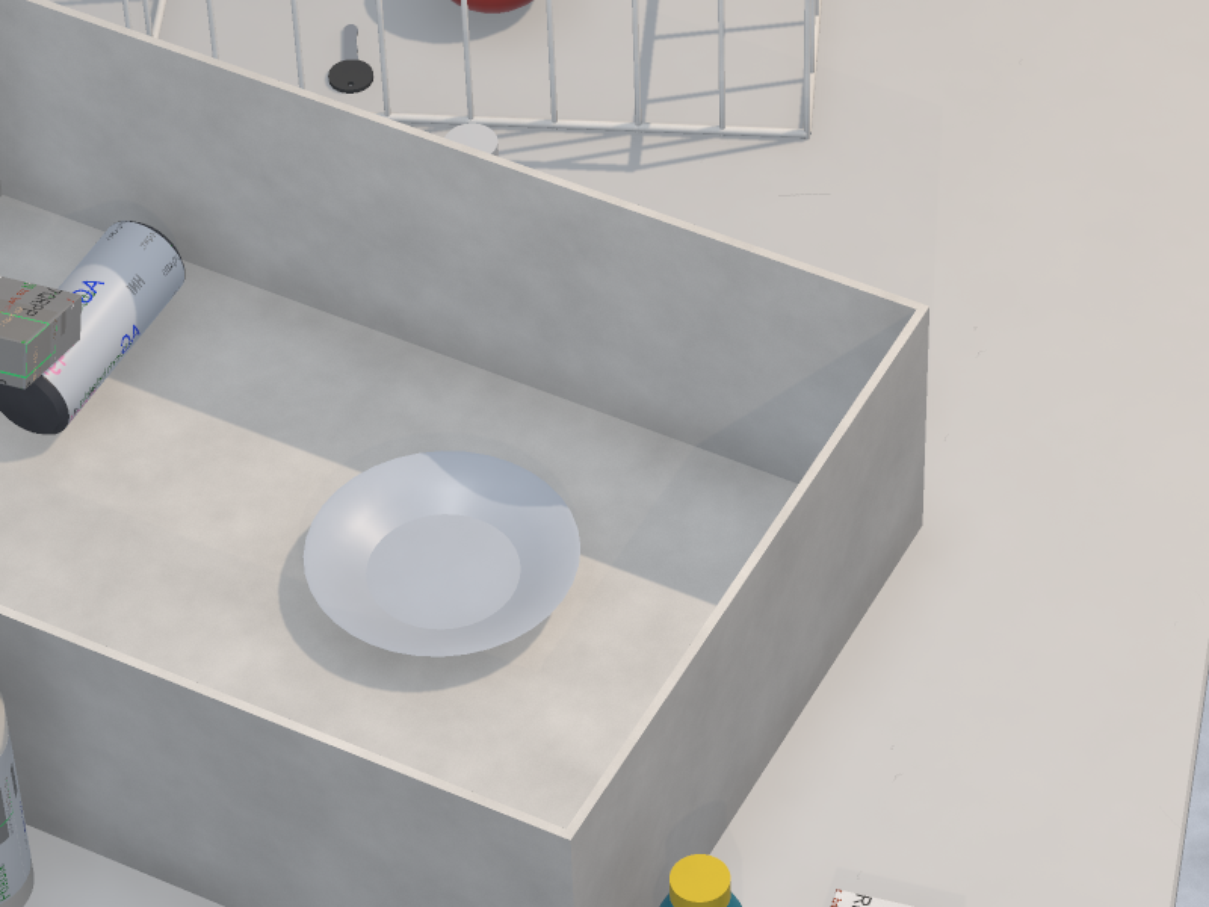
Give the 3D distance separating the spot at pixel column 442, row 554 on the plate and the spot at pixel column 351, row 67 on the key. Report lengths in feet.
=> 1.3
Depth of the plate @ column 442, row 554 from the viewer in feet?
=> 8.8
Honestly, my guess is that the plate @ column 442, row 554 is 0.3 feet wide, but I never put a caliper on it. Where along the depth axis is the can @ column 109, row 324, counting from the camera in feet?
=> 9.1
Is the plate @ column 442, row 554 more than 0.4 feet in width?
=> yes
